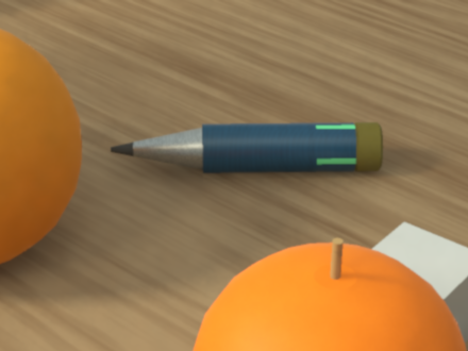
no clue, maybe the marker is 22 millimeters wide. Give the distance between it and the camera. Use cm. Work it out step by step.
Real size ≈ 1.8 cm
Endpoints: (246, 123), (247, 171)
Size in pixels = √((247 - 246)² + (171 - 123)²) = 48 px
Focal length ≈ 1120 px
Depth = focal length × real size / size in pixels = 1120 × 1.8 / 48 = 42.0 cm
